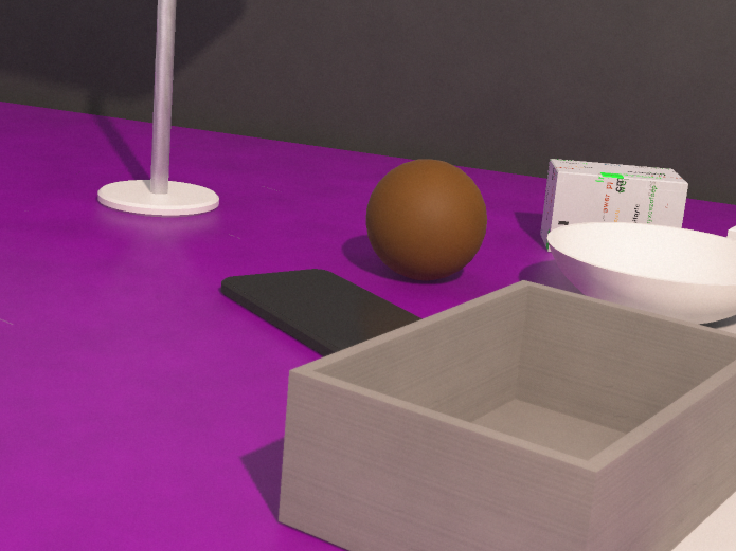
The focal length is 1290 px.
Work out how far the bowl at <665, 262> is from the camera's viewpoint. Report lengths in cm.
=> Its depth is about 80.5 cm.
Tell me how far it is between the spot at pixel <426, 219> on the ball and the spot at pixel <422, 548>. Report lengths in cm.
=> Approximately 33.7 cm.
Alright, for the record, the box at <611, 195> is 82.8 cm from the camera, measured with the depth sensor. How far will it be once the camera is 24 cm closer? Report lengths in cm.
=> That would be 58.8 cm.
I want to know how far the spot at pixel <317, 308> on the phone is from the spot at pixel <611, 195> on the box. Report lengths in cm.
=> It comes to 25.9 cm.
